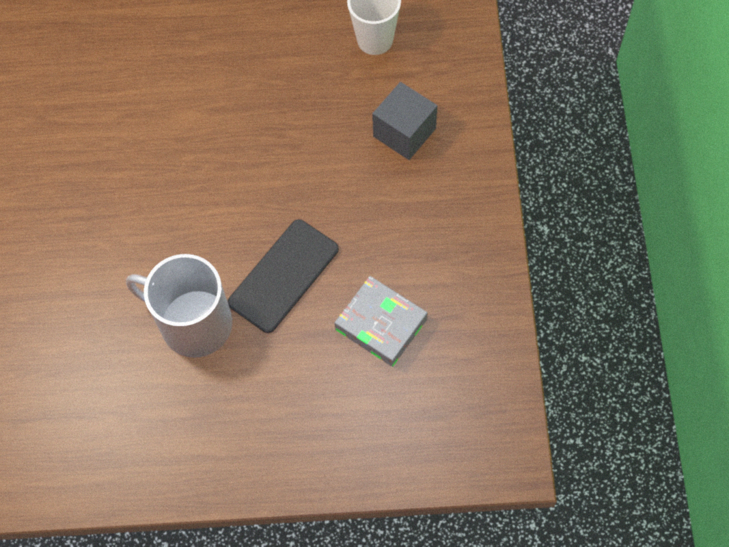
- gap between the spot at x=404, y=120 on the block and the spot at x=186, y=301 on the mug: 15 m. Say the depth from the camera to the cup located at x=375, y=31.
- 1.57 m.
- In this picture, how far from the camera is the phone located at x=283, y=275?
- 1.5 m.
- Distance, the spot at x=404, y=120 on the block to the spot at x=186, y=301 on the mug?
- About 0.35 m, going by the photo. Is 15 m a typo?
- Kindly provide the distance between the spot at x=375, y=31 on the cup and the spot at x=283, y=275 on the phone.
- 0.34 m.
